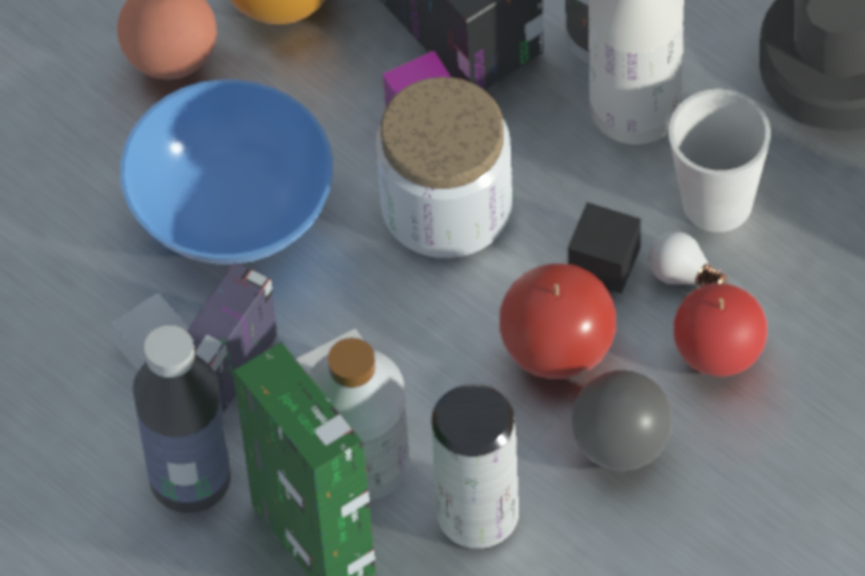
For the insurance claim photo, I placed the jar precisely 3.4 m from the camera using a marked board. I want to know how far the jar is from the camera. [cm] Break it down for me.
Distance from the camera: about 340.0 cm (from the question)
There's nothing to calculate: the depth is 340.0 cm.
